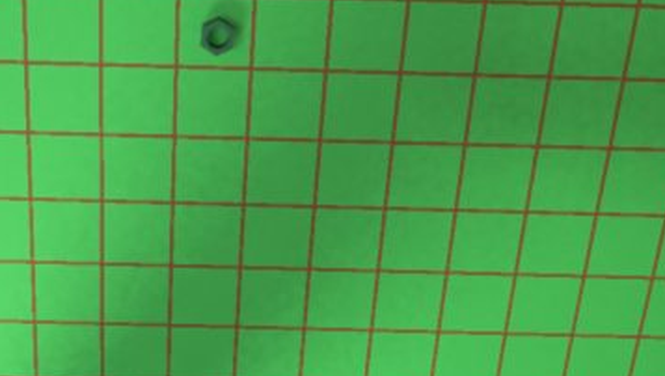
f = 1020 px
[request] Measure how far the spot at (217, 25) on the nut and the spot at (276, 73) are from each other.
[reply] 3.3 centimeters or so.
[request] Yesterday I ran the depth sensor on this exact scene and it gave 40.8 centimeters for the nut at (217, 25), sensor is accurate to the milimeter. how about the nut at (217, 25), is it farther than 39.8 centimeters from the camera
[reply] Yes.
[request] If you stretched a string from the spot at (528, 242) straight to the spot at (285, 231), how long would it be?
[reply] 10.9 centimeters
